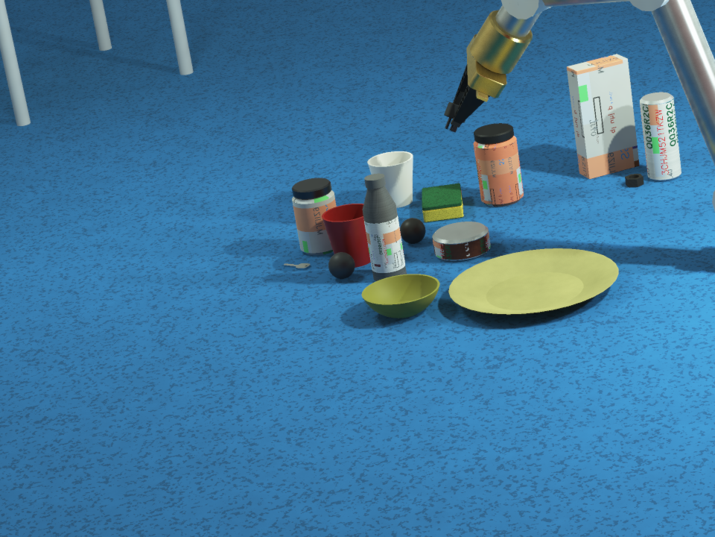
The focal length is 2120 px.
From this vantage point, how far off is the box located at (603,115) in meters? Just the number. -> 3.4
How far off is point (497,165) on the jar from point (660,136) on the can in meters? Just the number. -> 0.26
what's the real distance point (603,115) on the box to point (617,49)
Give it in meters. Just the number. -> 0.74
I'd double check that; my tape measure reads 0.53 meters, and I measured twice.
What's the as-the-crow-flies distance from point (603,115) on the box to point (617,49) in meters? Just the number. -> 0.53
